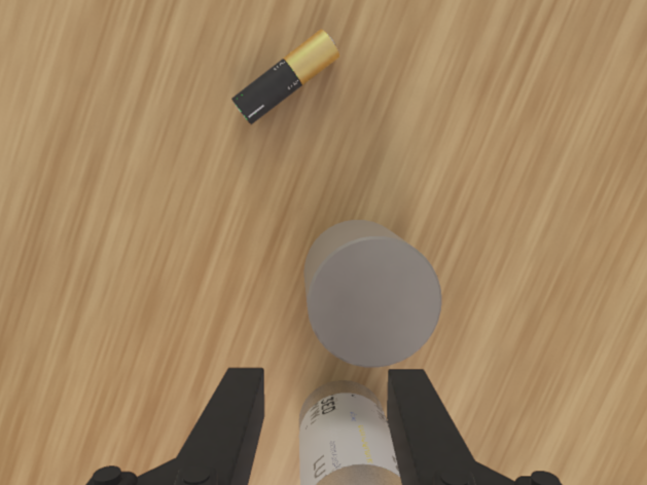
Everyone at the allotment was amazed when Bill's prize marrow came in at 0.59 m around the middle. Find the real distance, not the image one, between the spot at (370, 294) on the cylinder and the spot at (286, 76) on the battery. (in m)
The distance from the spot at (370, 294) on the cylinder to the spot at (286, 76) on the battery is 0.1 m.
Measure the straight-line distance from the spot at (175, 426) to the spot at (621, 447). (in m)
As the crow flies, the spot at (175, 426) to the spot at (621, 447) is 0.23 m.
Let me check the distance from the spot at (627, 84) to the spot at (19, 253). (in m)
The distance from the spot at (627, 84) to the spot at (19, 253) is 0.3 m.
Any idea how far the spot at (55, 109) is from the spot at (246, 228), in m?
The Euclidean distance from the spot at (55, 109) to the spot at (246, 228) measures 0.1 m.
